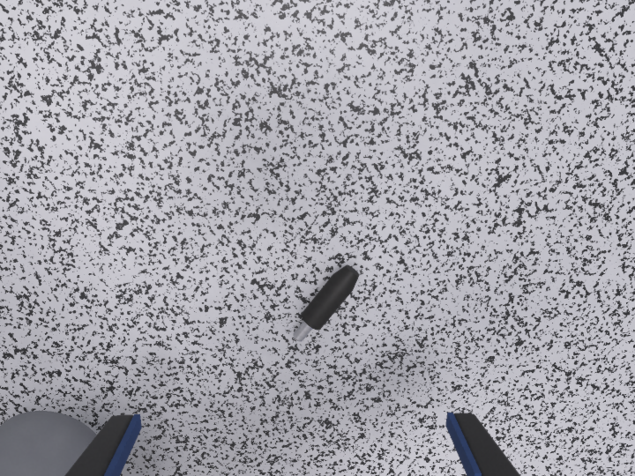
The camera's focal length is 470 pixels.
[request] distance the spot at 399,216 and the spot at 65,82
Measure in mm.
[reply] Around 146 mm.
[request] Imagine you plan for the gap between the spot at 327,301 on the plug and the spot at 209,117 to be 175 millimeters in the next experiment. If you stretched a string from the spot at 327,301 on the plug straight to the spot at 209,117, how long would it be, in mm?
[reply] Somewhere around 92 mm.
